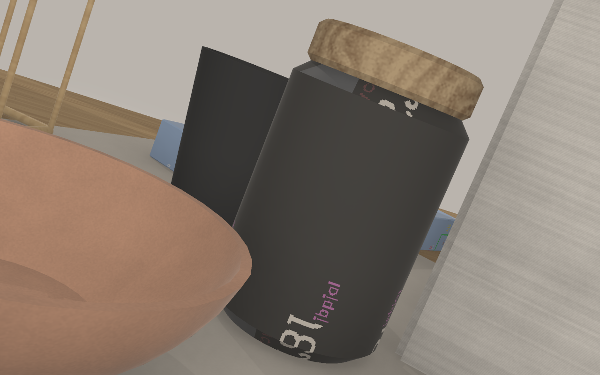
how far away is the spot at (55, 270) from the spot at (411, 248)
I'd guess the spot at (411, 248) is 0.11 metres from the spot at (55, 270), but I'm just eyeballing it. 0.115 metres.
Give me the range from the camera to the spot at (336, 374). 0.22 metres.
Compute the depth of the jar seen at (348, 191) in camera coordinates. 0.204 metres.
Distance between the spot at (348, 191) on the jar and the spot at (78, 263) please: 0.087 metres.
